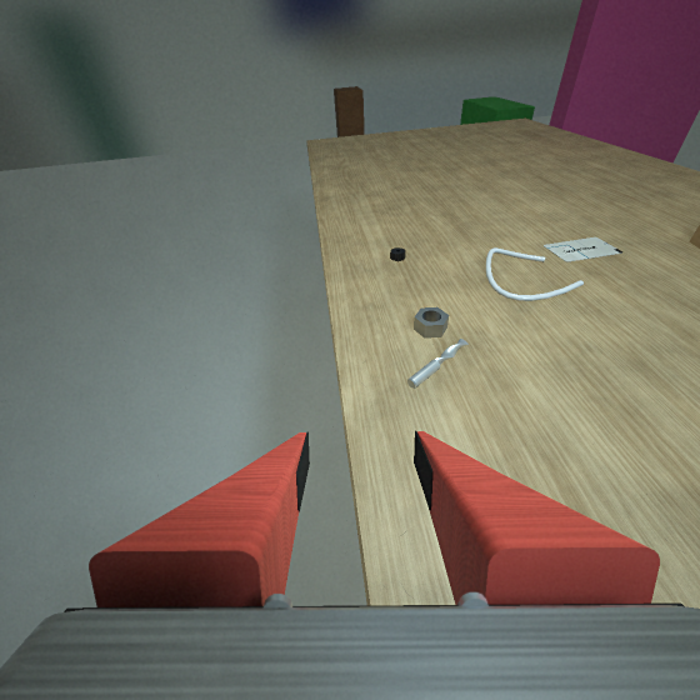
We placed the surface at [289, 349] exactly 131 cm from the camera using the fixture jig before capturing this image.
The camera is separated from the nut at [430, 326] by 36 cm.
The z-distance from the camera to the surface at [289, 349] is 131 cm.
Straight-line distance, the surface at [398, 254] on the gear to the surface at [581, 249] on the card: 26 cm.
